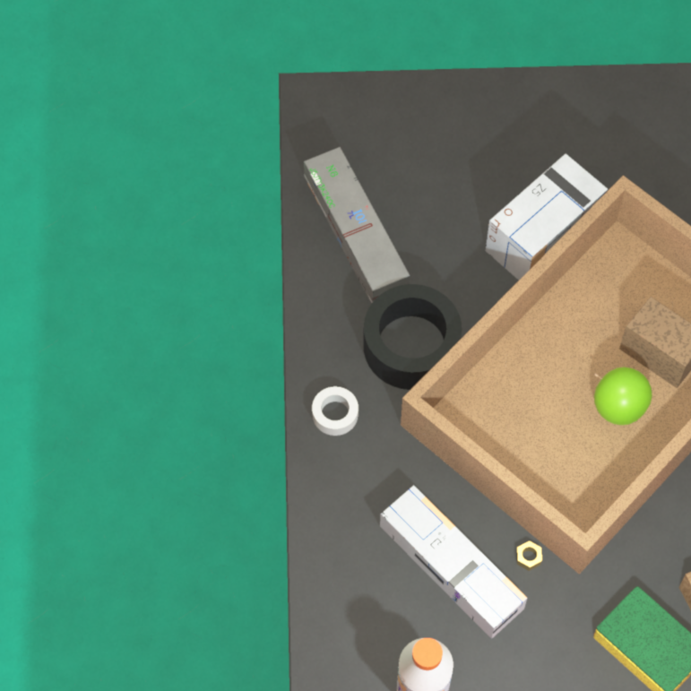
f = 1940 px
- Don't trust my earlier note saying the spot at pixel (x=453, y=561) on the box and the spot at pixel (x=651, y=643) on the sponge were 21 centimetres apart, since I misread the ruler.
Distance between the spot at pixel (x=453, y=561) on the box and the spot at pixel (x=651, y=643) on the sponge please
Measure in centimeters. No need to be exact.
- 22 centimetres
